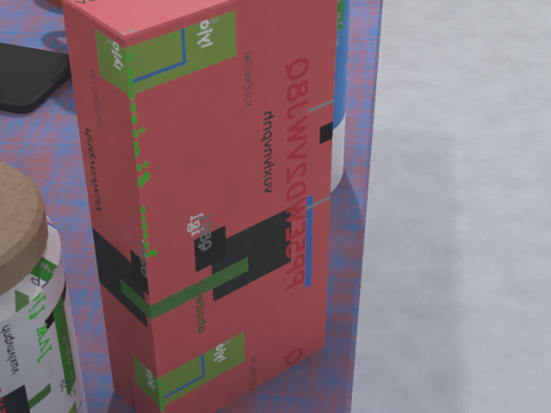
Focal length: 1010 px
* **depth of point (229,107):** 346mm
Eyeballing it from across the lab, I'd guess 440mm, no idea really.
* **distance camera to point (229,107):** 346mm
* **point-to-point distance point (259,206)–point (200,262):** 31mm
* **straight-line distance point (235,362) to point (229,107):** 121mm
